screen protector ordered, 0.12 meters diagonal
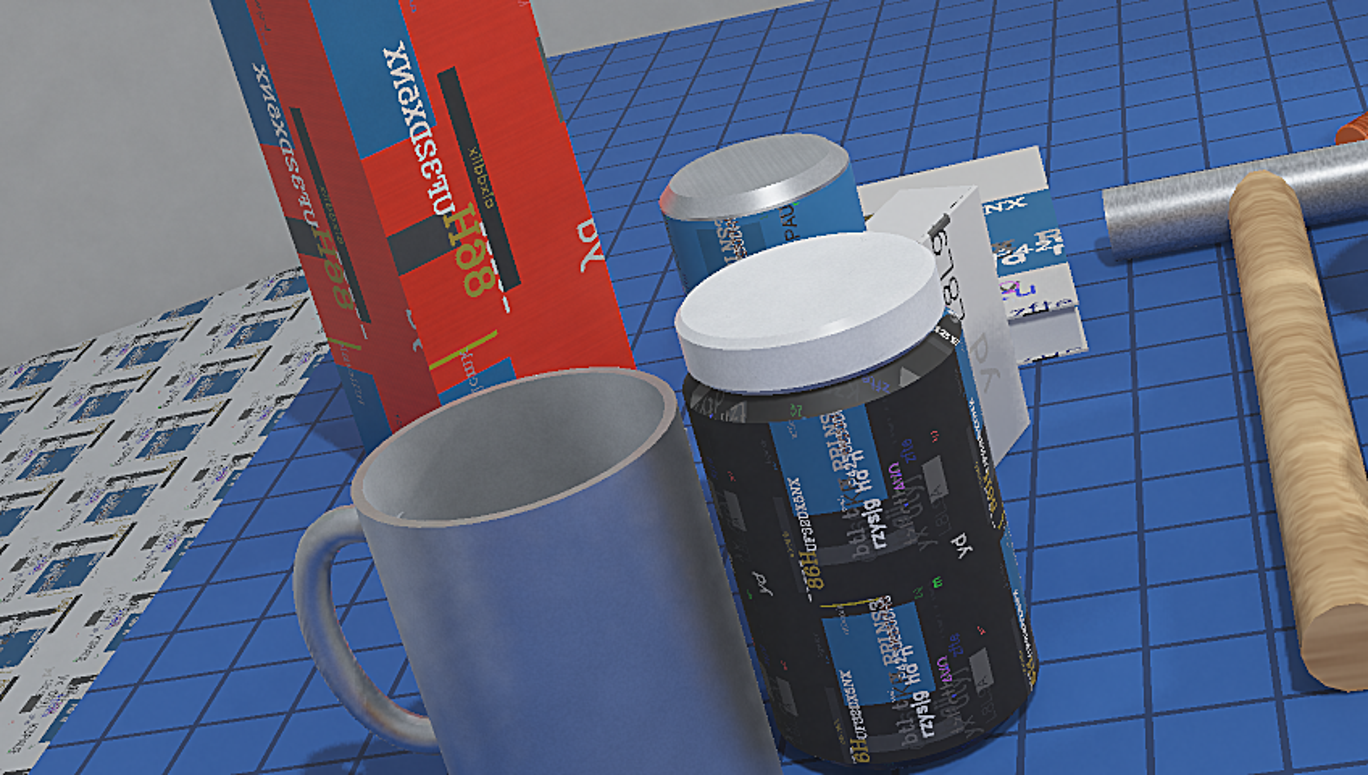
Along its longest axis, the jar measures 0.134 meters.
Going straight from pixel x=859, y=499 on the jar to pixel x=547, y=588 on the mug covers 0.078 meters.
